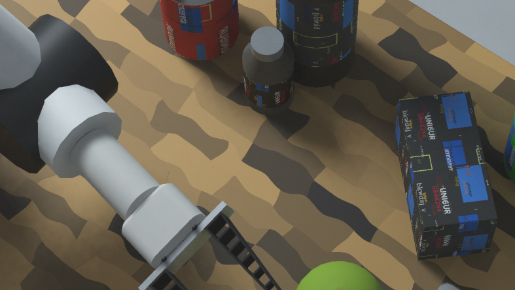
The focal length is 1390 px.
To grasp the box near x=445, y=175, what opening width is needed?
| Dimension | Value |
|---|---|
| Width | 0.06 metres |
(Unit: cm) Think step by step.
Real size = 6.0 cm (as stated)
There's nothing to calculate: the width is 6.0 cm.
